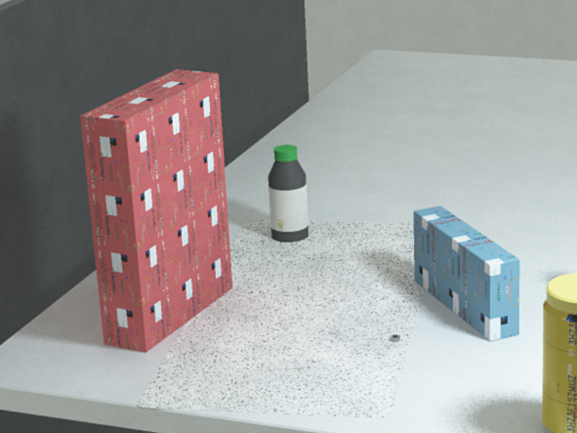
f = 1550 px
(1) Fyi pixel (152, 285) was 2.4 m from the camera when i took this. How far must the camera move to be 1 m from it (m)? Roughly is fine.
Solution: 1.4 m
